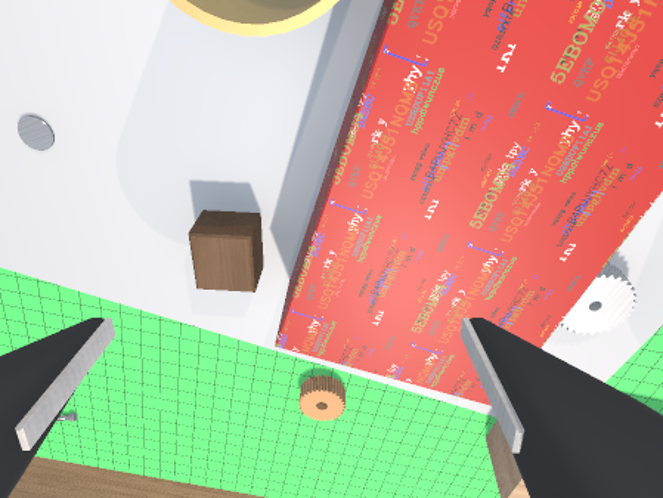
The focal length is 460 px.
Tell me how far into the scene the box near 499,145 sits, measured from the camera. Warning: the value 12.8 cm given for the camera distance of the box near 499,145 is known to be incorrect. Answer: Along the camera's viewing axis, the box near 499,145 is 17 cm out.
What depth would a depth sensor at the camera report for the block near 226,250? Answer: Seen from the camera, the block near 226,250 lies at a depth of 23.7 cm.
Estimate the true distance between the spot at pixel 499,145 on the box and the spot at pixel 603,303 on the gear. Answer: The vector from the spot at pixel 499,145 on the box to the spot at pixel 603,303 on the gear has a length of 14.2 cm.
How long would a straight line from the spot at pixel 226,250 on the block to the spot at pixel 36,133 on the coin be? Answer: The vector from the spot at pixel 226,250 on the block to the spot at pixel 36,133 on the coin has a length of 11.6 cm.
